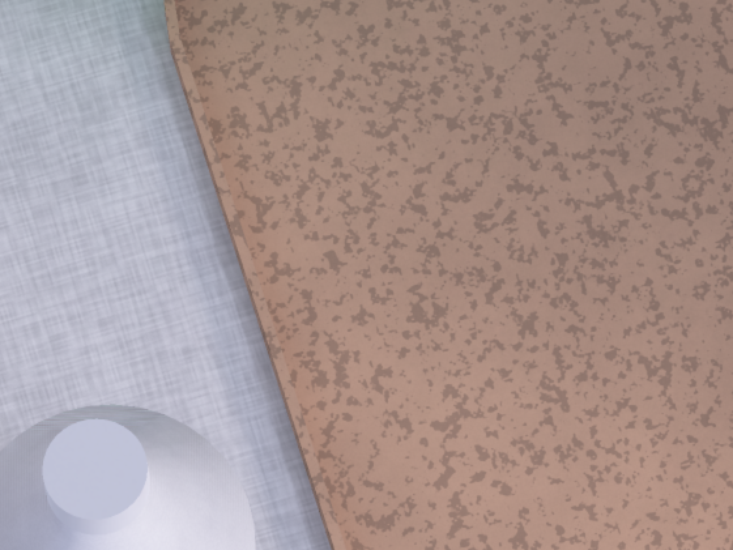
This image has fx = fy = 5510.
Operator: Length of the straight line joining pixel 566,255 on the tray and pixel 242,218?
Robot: Roughly 0.11 metres.
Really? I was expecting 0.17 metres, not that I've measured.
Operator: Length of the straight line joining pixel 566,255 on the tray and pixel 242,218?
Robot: Roughly 0.11 metres.
